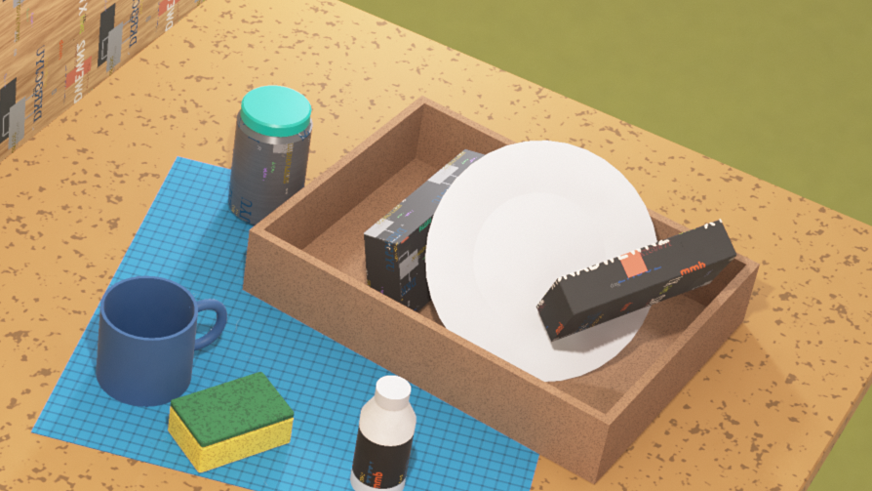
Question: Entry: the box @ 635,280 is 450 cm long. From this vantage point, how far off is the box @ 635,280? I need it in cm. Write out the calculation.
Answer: 450 cm can't be right, so I'll go by the picture.
Actual size ≈ 19.1 cm
Opposite edges: (539, 315), (732, 244)
Size in pixels = √((732 − 539)² + (315 − 244)²) = 206 px
Focal length ≈ 2360 px
Distance = focal length × actual size / size in pixels = 2360 × 19.1 / 206 = 218.8 cm
